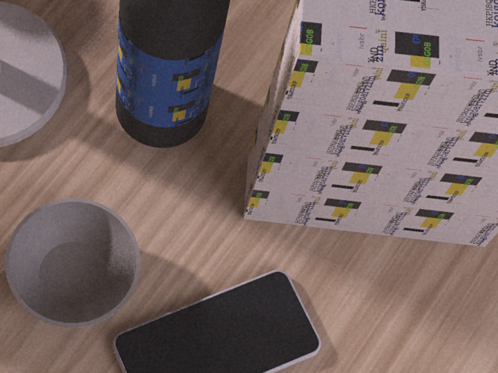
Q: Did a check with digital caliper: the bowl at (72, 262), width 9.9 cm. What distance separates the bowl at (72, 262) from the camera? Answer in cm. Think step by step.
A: Physical size = 9.9 cm (your figure)
Edges: (25, 309), (119, 215)
Size in the image = sqrt((119 - 25)**2 + (309 - 215)**2) = 133 px
Focal length ~ 1150 px
Distance from the camera = focal length * physical size / size in the image = 1150 * 9.9 / 133 = 85.6 cm
